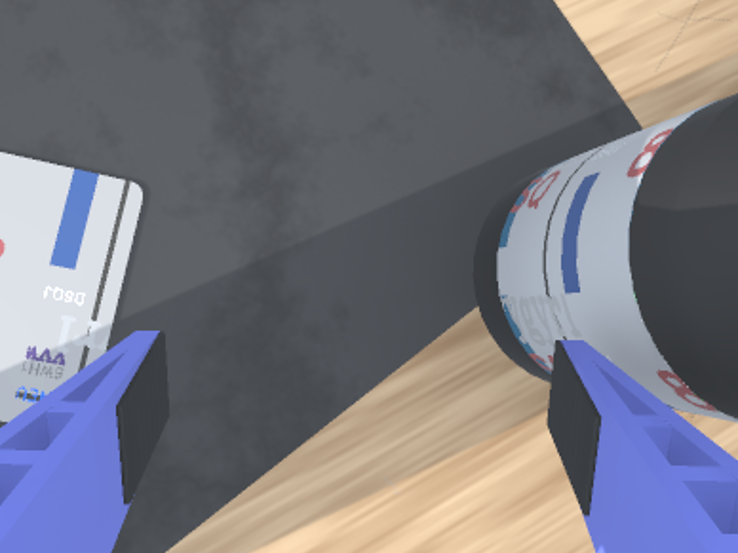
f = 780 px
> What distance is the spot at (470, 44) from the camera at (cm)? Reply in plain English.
Roughly 18.7 centimetres from the viewpoint.
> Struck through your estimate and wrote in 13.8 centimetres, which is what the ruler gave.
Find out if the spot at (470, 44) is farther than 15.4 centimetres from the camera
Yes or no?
No
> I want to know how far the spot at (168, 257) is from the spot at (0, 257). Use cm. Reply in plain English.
Straight line: 2.5 centimetres.
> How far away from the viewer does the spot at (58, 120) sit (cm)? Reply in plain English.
12.2 centimetres from the camera.
